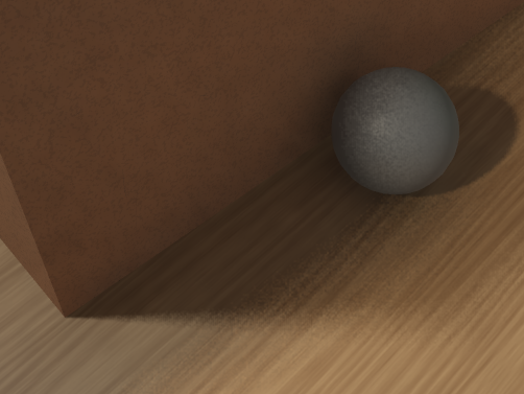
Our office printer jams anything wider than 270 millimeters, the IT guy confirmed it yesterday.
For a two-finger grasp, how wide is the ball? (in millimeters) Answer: roughly 38 millimeters
